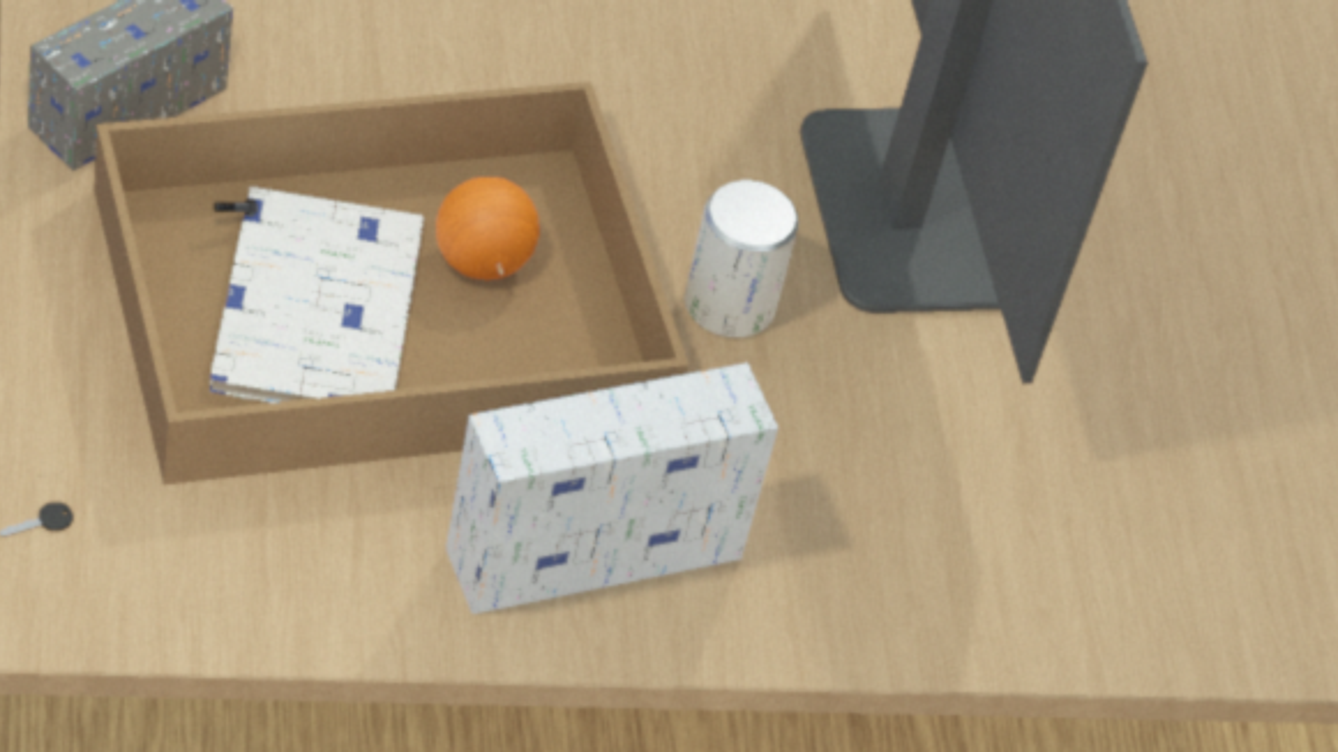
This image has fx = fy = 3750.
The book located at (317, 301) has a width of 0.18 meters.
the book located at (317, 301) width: 0.18 meters
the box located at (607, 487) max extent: 0.31 meters
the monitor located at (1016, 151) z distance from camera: 3.7 meters
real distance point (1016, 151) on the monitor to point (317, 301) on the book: 0.72 meters
